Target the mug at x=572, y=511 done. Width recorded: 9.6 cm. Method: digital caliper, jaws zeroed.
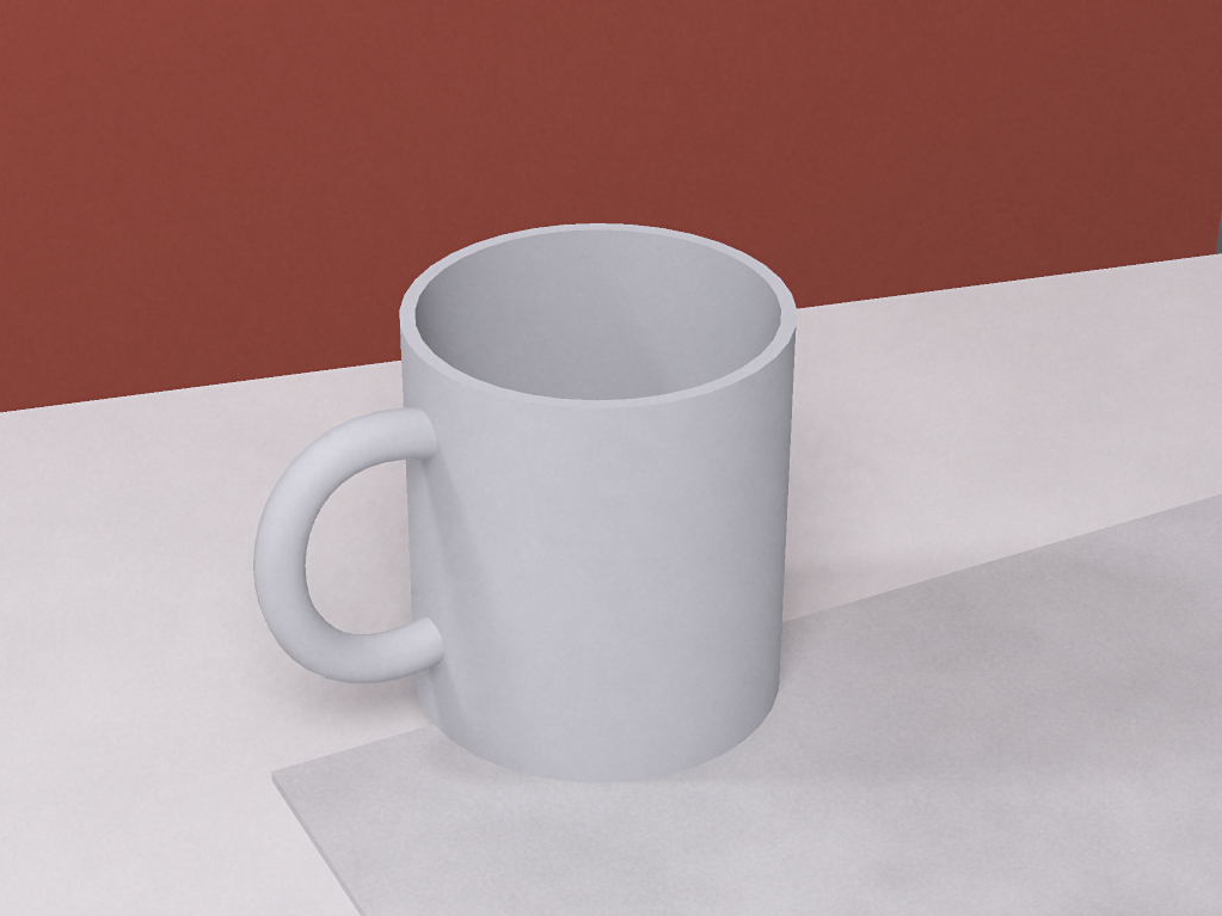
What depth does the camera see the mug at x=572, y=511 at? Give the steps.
Actual span ≈ 9.6 cm, as given
Opposite edges: (273, 487), (786, 511)
Span in pixels = √((786 − 273)² + (511 − 487)²) = 514 px
Focal length ≈ 2670 px
Distance from the camera = focal length × actual span ÷ span in pixels = 2670 × 9.6 ÷ 514 = 49.9 cm
